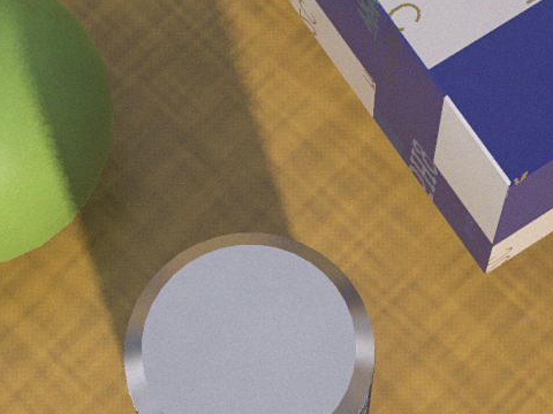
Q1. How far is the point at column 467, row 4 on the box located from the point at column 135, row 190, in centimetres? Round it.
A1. about 12 cm

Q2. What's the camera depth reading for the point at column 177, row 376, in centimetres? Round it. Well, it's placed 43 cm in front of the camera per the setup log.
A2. 43 cm

